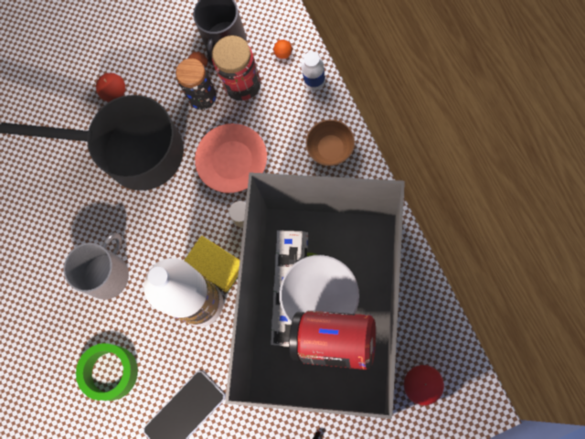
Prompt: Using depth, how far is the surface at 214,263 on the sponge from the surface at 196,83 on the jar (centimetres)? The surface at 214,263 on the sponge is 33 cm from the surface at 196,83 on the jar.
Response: 33 centimetres

